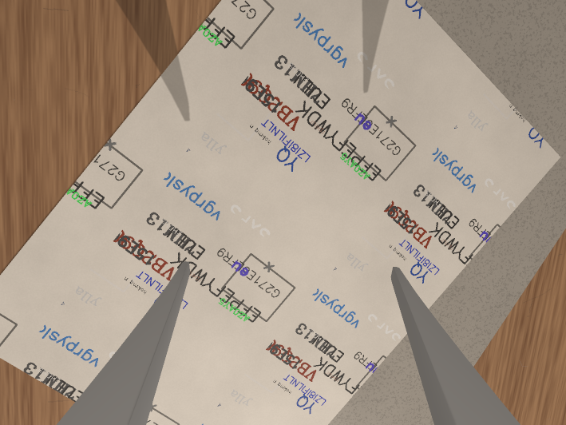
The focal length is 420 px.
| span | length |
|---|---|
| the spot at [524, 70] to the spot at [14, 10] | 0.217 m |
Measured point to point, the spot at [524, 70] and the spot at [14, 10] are 0.217 m apart.
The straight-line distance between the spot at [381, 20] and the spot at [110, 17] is 0.112 m.
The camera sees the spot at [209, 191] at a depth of 0.183 m.
